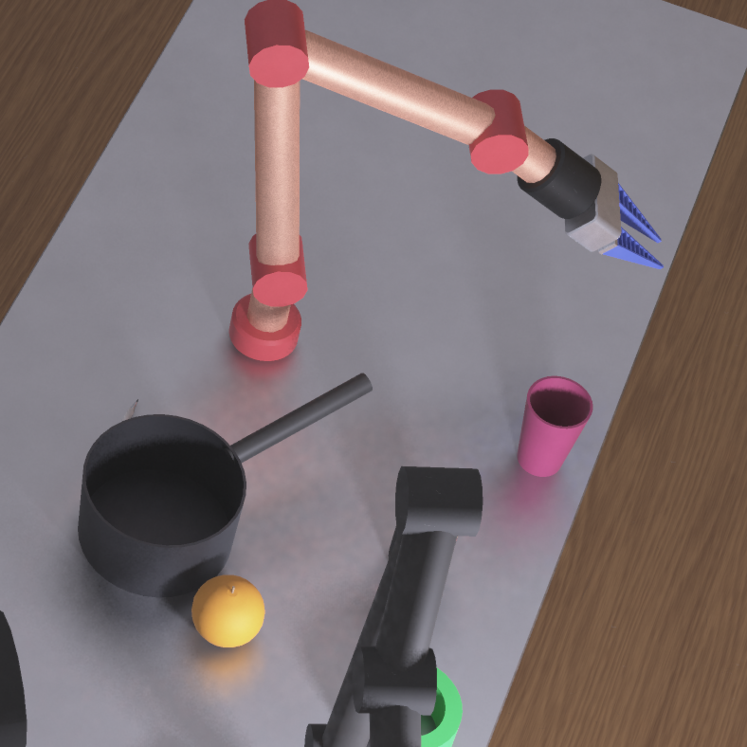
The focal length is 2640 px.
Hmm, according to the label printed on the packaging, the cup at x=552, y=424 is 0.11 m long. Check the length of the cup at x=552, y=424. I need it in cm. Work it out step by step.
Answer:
Real span = 11.0 cm (given)
There's nothing to calculate: the length is 11.0 cm.
